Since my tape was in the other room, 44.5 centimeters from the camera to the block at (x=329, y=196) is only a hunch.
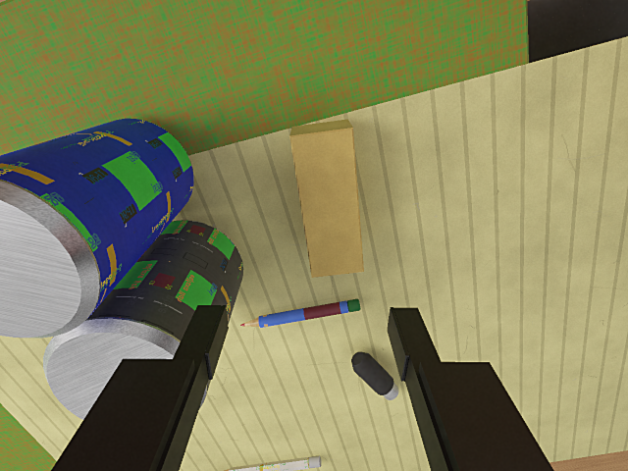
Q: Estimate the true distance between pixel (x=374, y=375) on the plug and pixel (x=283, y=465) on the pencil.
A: About 16.3 centimeters.
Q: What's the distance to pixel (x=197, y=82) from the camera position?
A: Pixel (x=197, y=82) sits about 20.5 centimeters away.
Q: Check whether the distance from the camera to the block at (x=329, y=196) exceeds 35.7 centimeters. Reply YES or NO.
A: NO
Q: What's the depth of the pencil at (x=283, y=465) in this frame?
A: It's 35.9 centimeters away.
